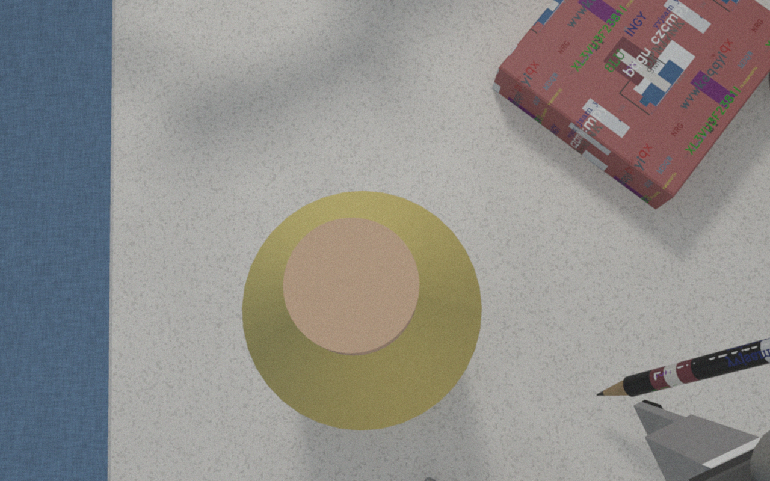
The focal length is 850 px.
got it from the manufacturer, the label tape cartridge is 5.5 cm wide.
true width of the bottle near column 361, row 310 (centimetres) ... 6.6
